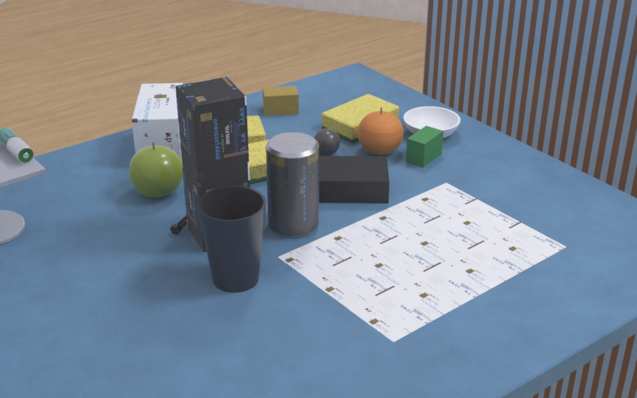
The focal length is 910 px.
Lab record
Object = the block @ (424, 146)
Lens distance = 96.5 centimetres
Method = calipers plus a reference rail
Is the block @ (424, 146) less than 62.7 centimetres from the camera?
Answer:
nope
